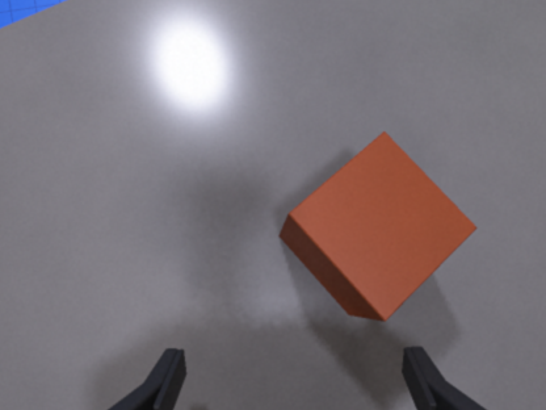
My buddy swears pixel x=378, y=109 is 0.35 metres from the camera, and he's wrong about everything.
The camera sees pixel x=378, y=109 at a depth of 0.19 metres.
